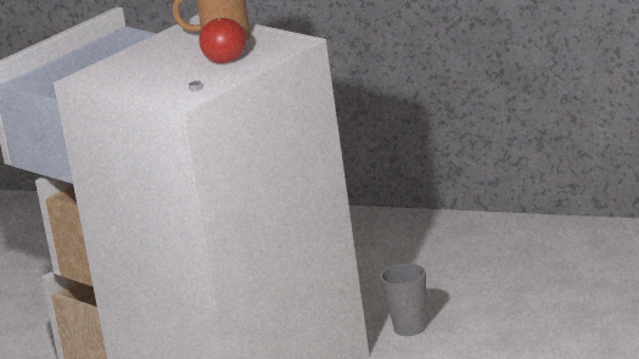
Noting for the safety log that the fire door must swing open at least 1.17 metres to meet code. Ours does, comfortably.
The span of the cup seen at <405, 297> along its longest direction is 0.11 metres.
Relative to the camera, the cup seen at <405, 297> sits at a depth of 3.47 metres.
